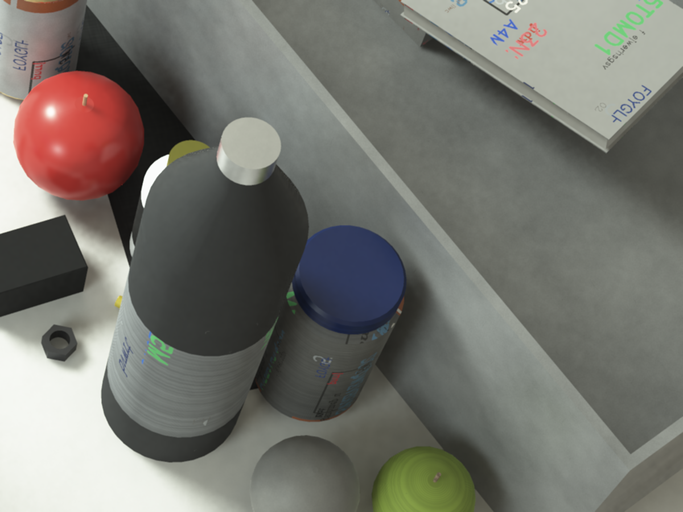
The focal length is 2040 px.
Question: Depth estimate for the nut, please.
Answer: I'd estimate 1.282m.

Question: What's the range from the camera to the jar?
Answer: Close to 1.175m.

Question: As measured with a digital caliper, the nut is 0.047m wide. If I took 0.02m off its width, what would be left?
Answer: Going by the figure you gave, it's 0.027m.

